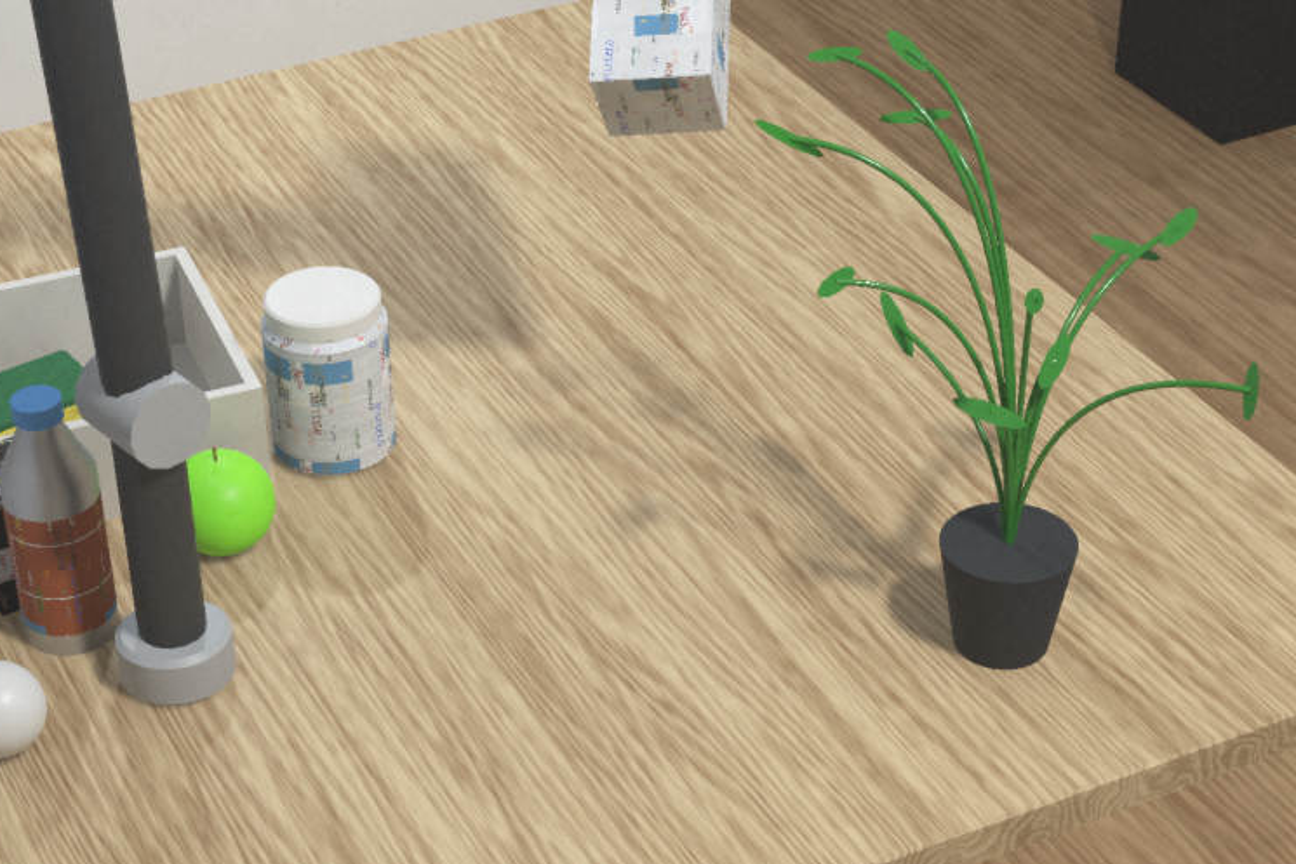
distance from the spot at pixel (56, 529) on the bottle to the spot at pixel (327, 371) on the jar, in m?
0.24 m
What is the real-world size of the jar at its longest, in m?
0.14 m
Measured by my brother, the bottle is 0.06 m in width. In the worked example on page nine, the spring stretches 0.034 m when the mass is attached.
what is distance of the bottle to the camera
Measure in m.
1.76 m
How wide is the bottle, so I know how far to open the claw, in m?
0.06 m
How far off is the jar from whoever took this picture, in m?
1.92 m
